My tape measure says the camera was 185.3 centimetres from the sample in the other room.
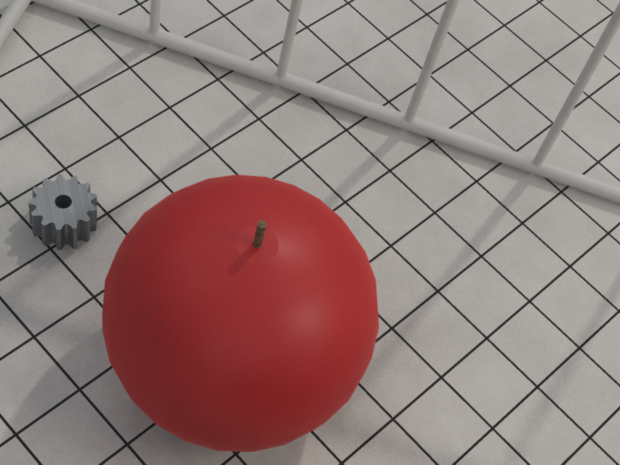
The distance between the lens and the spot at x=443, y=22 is 38.3 centimetres.
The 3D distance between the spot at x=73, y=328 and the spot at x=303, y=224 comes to 9.7 centimetres.
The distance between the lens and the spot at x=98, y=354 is 36.1 centimetres.
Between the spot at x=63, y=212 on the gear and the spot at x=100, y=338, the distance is 4.4 centimetres.
